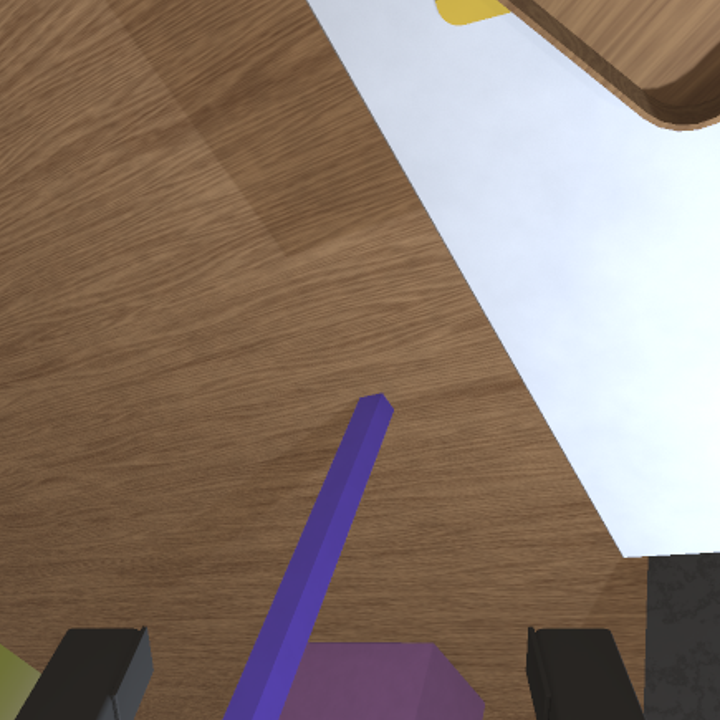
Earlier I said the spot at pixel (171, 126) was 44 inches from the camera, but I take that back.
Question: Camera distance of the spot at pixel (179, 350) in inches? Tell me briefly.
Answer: It's about 79.8 inches away.

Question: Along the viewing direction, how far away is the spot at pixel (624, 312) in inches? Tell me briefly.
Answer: I'd say 16.6 inches.

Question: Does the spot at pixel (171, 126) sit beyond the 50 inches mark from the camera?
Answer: yes

